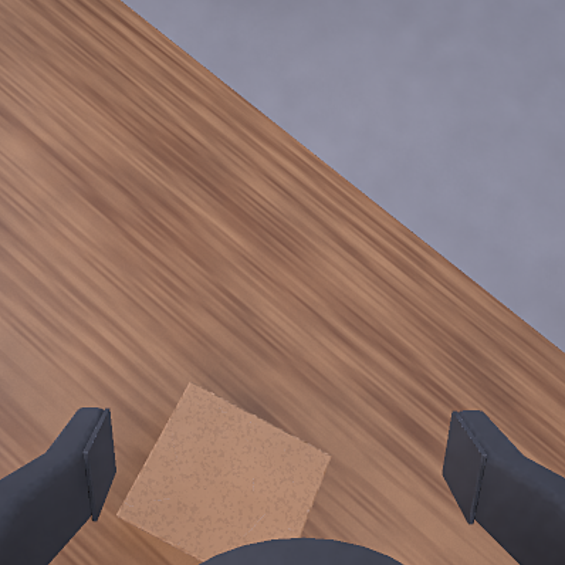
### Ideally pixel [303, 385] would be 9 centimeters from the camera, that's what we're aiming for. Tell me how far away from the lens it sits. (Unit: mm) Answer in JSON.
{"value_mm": 284}

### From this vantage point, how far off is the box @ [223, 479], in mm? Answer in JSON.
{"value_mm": 205}

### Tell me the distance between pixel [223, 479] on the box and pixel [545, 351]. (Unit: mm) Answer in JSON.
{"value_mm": 230}

